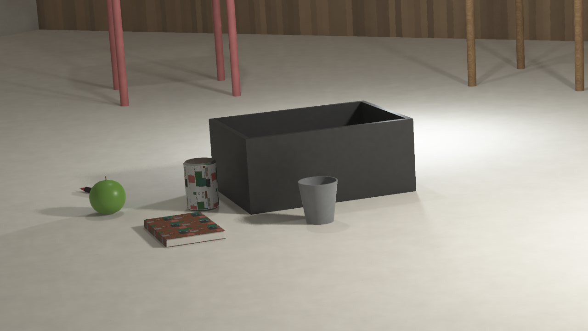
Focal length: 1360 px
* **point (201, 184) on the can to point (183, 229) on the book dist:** 0.22 m
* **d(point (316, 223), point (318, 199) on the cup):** 0.06 m
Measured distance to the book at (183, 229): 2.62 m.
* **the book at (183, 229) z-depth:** 2.62 m
